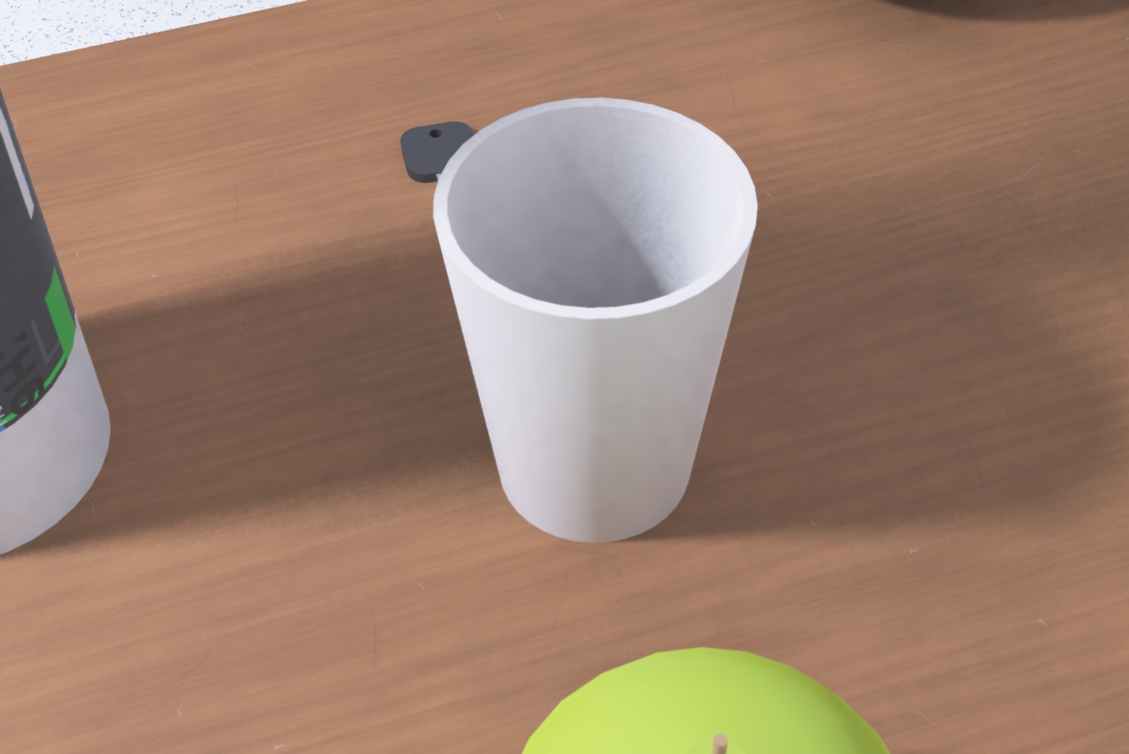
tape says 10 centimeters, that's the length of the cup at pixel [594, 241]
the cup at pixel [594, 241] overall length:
10 centimeters.
